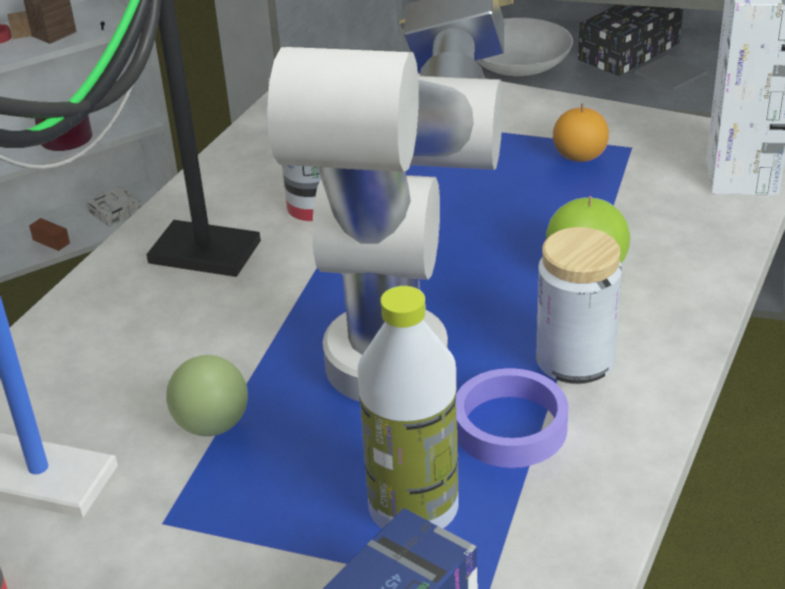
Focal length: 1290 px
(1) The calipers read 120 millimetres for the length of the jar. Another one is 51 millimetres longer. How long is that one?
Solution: That would be 171 millimetres.
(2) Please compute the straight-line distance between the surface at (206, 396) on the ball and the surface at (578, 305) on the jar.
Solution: Straight line: 280 millimetres.
